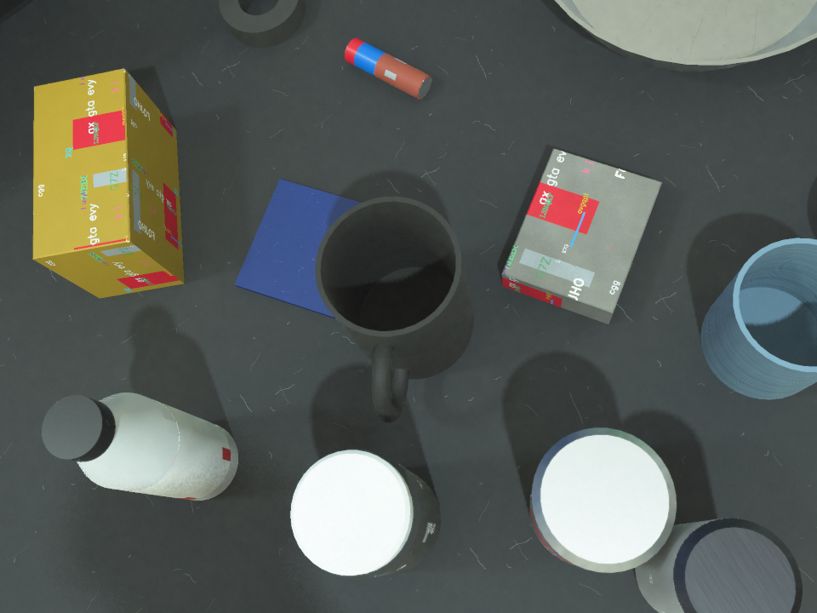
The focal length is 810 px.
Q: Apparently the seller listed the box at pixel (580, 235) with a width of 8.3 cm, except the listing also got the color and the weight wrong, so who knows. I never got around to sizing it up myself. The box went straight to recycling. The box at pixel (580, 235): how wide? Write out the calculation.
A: Depth ≈ 51.0 cm
Endpoints: (527, 213), (635, 254)
Apparent size = √((635 - 527)² + (254 - 213)²) = 116 px
Actual size = depth × apparent size / focal length = 51.0 × 116 / 810 = 7.3 cm
